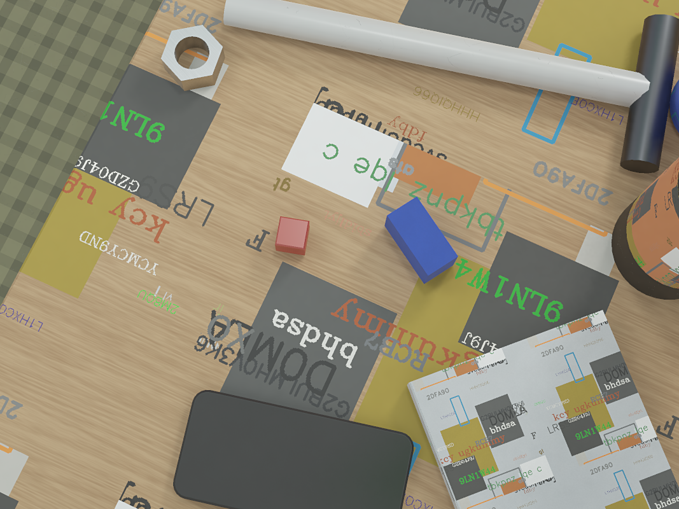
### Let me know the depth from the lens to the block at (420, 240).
76.2 cm.

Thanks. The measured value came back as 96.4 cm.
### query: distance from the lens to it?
96.4 cm.

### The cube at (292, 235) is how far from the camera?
97.5 cm.

